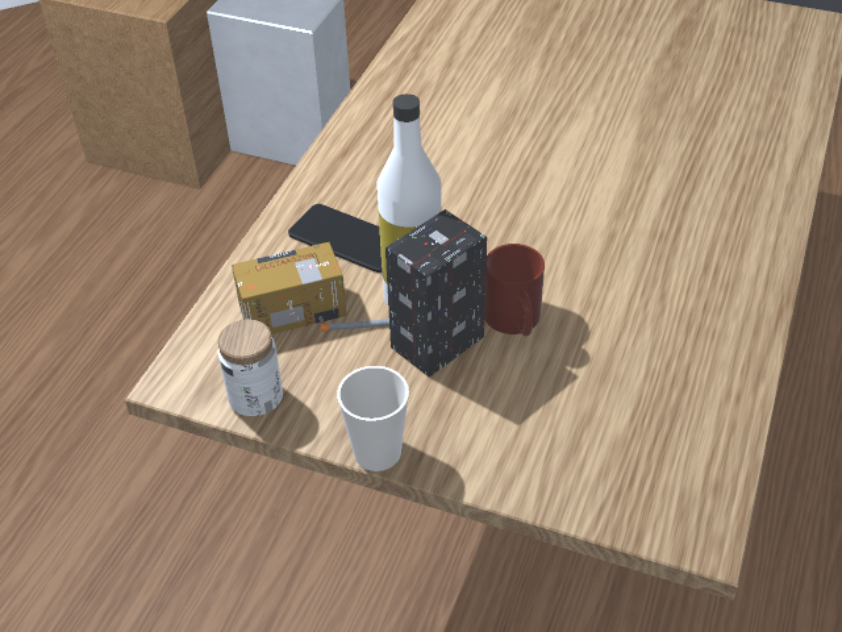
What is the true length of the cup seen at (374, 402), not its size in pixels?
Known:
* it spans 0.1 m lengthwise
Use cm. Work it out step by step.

Physical size = 10.0 cm (your figure)
No estimate is needed, so the answer is 10.0 cm.
